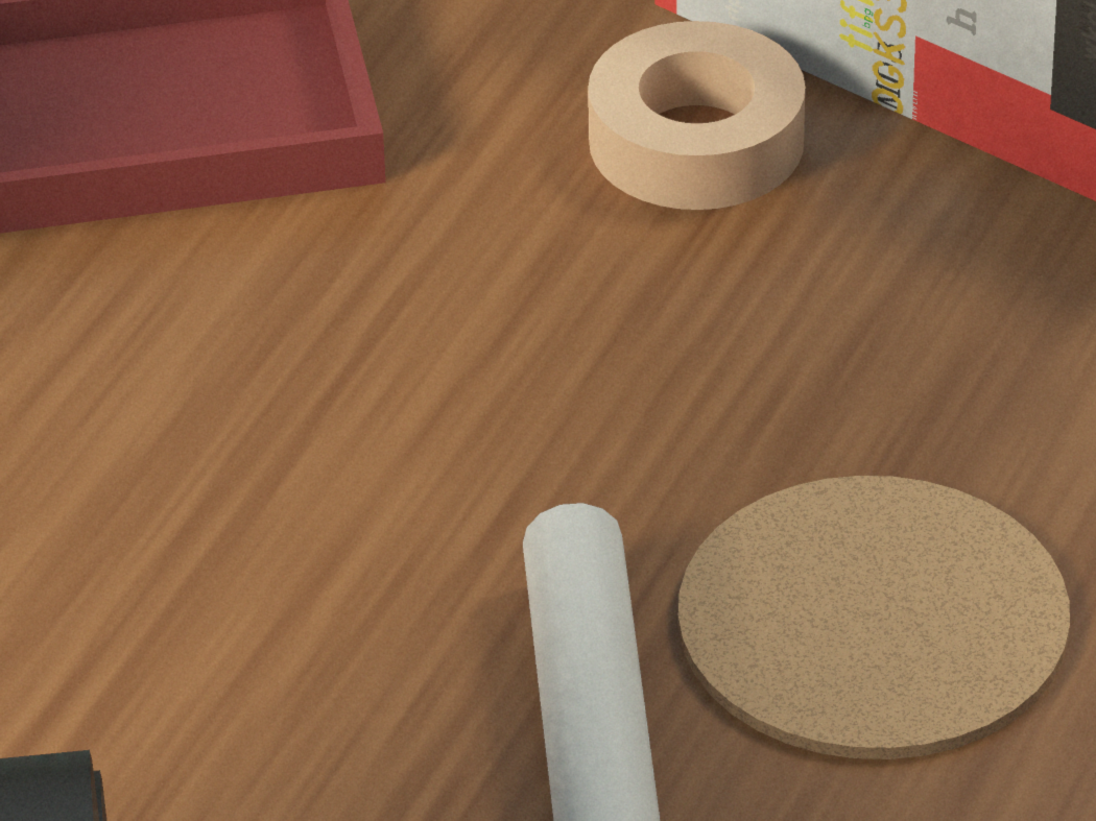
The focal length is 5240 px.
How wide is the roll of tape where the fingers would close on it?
6 cm
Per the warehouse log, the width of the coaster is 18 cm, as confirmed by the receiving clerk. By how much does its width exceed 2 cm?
16 cm
